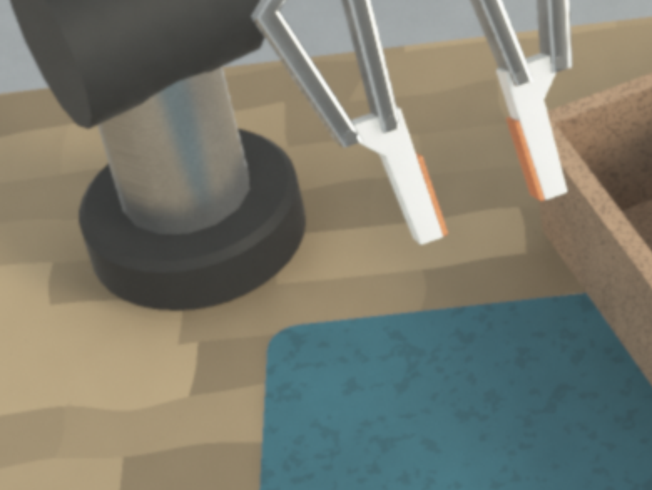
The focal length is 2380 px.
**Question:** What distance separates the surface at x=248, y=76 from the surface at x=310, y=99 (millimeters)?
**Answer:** Approx. 546 millimeters

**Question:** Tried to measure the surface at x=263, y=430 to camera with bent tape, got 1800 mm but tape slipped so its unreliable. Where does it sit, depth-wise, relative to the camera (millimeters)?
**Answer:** Approx. 1164 millimeters

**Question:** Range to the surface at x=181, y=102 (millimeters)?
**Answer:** Approx. 1181 millimeters

